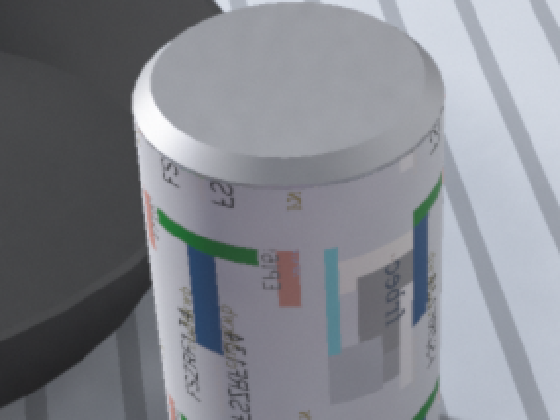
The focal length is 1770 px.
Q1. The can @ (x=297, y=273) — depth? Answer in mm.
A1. 363

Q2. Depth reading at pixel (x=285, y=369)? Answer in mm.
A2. 380

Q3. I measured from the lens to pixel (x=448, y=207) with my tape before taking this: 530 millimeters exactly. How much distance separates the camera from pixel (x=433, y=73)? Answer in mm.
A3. 373

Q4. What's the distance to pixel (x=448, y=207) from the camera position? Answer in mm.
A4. 530

